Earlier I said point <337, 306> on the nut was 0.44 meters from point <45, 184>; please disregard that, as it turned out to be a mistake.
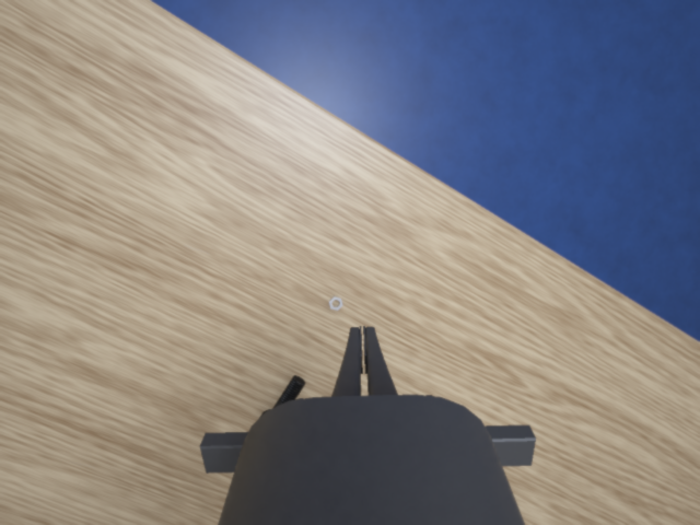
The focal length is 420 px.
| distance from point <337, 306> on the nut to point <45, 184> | 0.221 meters |
